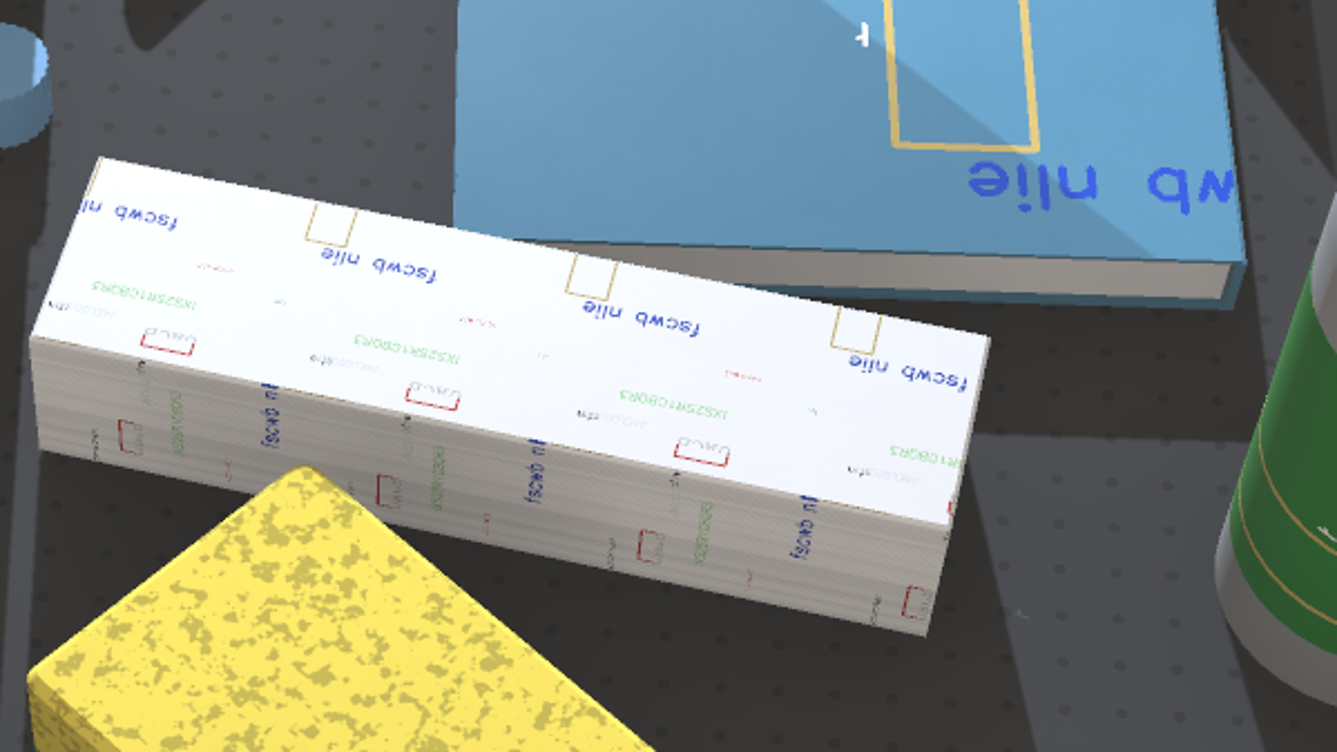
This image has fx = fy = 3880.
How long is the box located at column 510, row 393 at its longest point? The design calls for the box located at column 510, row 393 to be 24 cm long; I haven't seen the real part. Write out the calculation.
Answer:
Distance ≈ 71.4 cm
Edges: (47, 296), (958, 487)
Size in pixels = √((958 - 47)² + (487 - 296)²) = 931 px
Physical size = distance · size in pixels / focal length = 71.4 · 931 / 3880 = 17.1 cm
